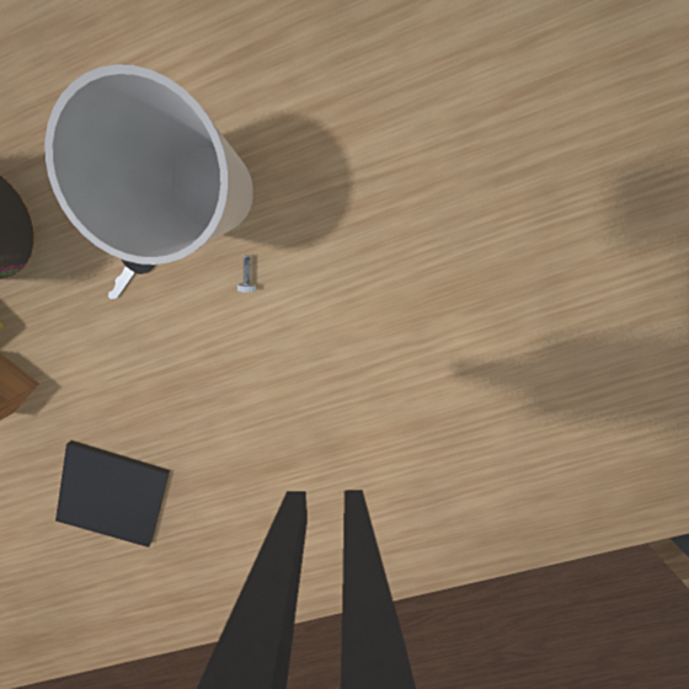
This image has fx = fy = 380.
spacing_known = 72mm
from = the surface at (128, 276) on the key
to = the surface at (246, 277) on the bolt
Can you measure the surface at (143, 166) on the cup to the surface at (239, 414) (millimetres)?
153mm
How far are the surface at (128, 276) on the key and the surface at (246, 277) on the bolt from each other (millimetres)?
Based on your figure, 72mm.
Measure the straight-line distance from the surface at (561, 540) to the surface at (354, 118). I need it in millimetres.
Straight line: 319mm.
